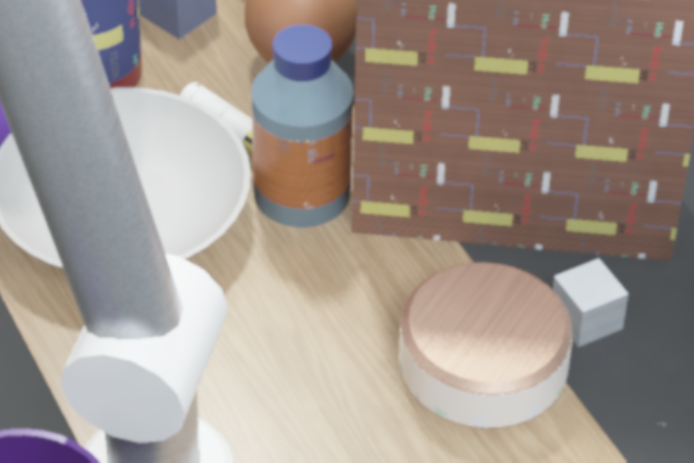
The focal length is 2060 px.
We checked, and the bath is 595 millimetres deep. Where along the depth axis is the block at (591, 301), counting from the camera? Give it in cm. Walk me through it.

Actual span ≈ 3.0 cm
Edge pixels: (567, 311), (622, 289)
Span in the image = √((622 − 567)² + (311 − 289)²) = 59 px
Distance = focal length × actual span / span in the image = 2060 × 3.0 / 59 = 104.7 cm
